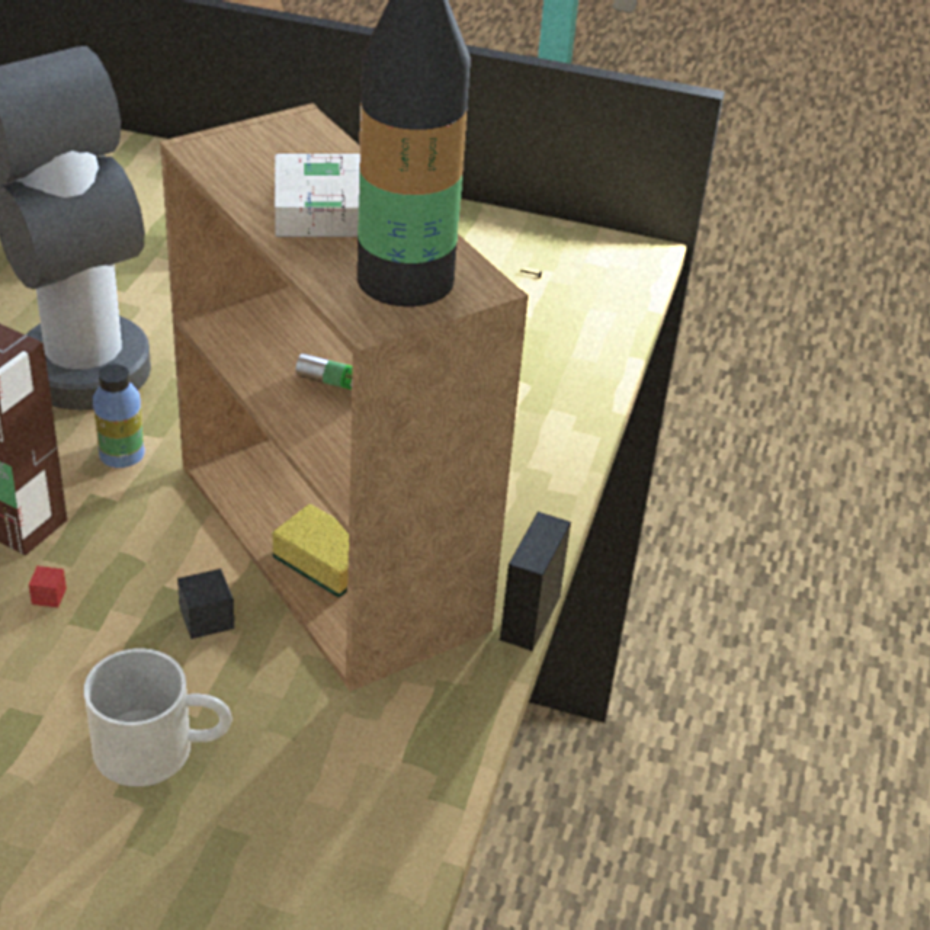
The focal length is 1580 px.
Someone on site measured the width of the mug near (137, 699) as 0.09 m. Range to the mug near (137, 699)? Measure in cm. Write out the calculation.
Physical size ≈ 9.0 cm, as given
Opposite edges: (93, 752), (185, 679)
Size in the image = √((185 - 93)² + (752 - 679)²) = 117 px
Distance from the camera = focal length × physical size / size in the image = 1580 × 9.0 / 117 = 121.5 cm
